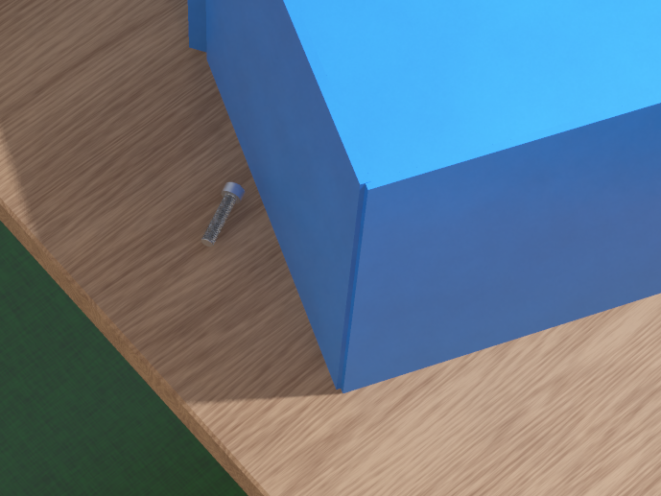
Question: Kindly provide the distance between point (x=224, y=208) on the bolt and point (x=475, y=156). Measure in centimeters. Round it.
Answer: about 27 cm

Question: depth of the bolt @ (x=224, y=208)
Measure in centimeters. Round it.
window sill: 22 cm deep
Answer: about 120 cm

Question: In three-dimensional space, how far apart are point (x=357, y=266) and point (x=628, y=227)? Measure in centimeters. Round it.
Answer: about 16 cm

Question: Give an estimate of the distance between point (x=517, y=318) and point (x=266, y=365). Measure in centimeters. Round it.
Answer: about 14 cm

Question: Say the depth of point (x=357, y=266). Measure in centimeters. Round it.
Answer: about 103 cm

